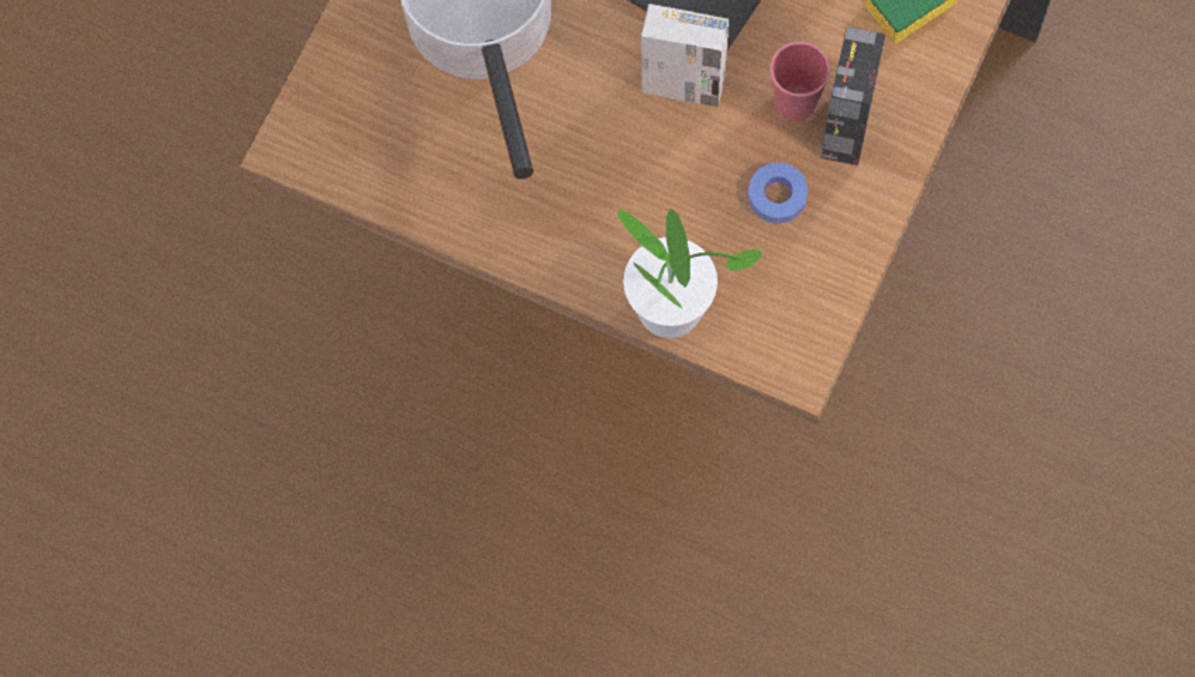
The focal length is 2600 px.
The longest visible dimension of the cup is 0.09 meters.
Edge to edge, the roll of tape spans 0.06 meters.
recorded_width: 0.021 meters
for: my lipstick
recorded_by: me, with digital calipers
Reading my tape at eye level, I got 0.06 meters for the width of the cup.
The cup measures 0.06 meters across.
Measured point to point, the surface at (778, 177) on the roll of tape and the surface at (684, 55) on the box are 0.18 meters apart.
